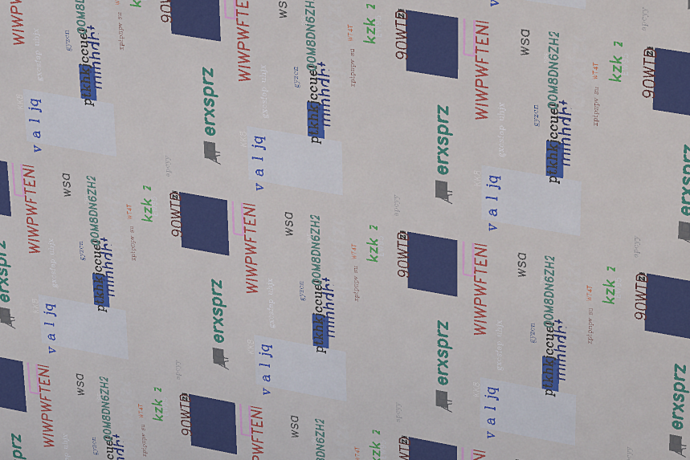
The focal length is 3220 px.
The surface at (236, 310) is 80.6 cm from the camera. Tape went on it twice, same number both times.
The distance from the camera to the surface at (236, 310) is 80.6 cm.
